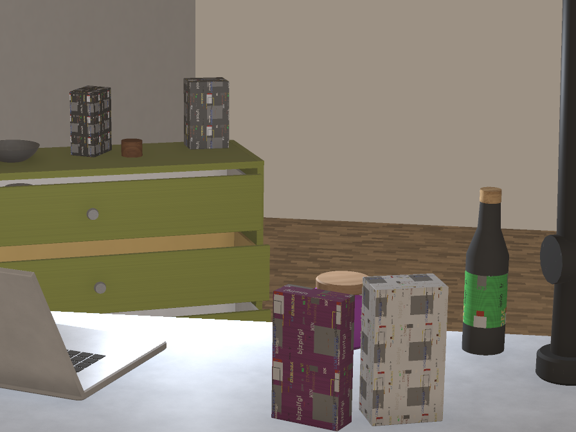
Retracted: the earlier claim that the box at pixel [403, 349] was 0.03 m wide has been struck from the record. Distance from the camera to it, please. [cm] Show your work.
Actual size ≈ 10.4 cm
Opposite edges: (361, 348), (445, 350)
Size in pixels = √((445 − 361)² + (350 − 348)²) = 84 px
Focal length ≈ 1670 px
Distance = focal length × actual size / size in pixels = 1670 × 10.4 / 84 = 206.8 cm
